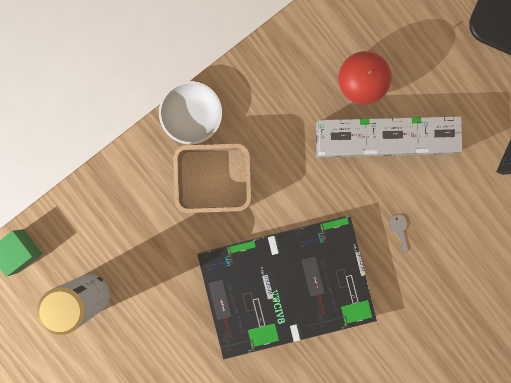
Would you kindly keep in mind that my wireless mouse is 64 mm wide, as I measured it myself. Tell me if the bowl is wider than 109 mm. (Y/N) N
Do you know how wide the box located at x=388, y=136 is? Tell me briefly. The width across the box located at x=388, y=136 works out to 46 mm.
